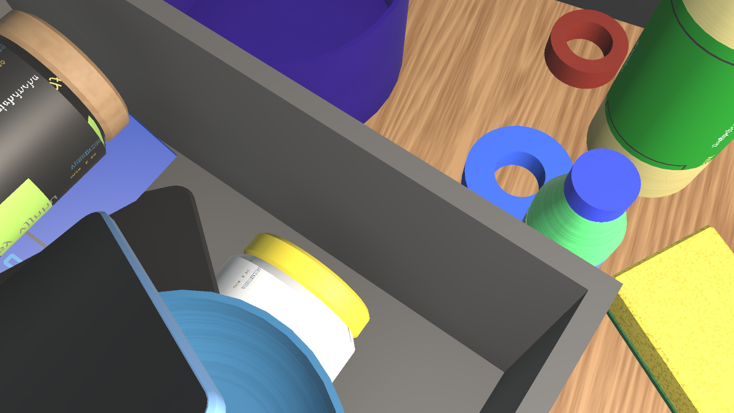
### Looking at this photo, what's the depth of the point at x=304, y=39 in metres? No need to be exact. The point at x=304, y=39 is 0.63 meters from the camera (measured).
0.63 meters.

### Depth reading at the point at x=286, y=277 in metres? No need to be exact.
0.43 meters.

